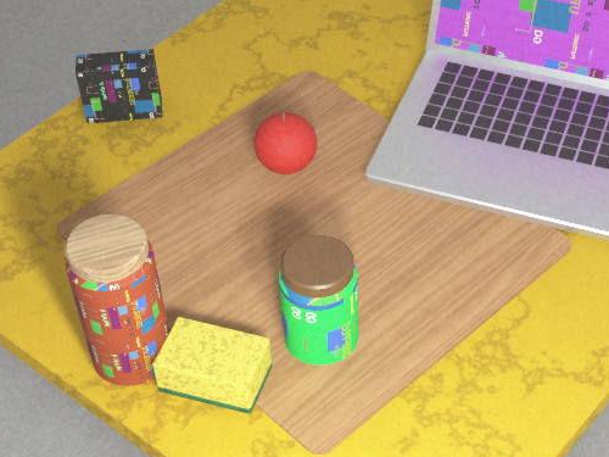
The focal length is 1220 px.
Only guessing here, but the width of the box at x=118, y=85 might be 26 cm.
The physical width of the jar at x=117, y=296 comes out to 7 cm.
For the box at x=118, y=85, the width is 8 cm.
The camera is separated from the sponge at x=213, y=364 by 104 cm.
